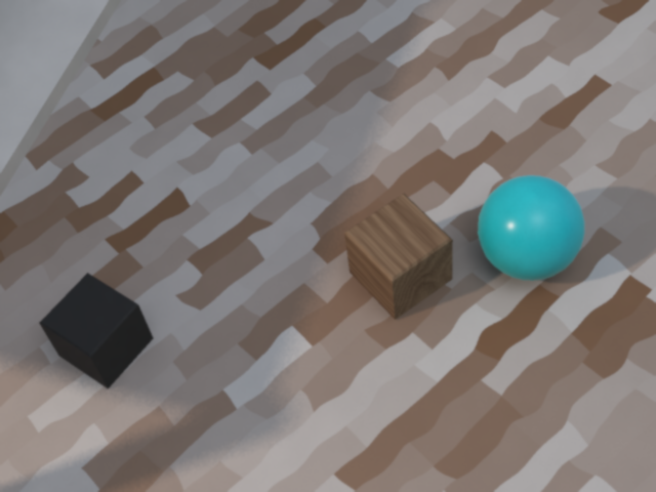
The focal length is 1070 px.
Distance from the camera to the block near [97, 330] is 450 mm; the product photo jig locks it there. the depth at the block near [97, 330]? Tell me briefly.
That's 450 mm.
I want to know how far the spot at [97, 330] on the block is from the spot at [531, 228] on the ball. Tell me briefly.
187 mm
